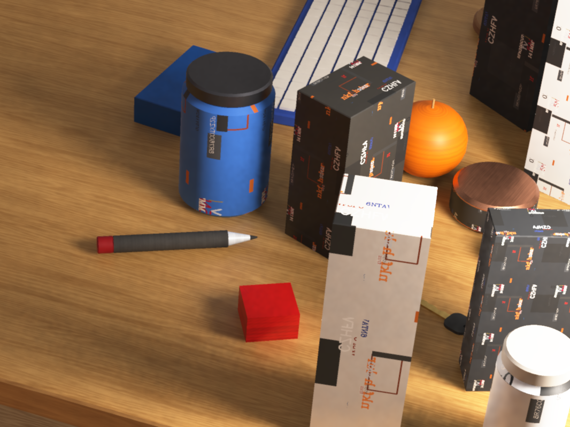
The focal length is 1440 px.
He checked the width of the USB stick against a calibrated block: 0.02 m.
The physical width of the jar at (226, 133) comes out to 0.08 m.
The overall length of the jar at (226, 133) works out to 0.16 m.
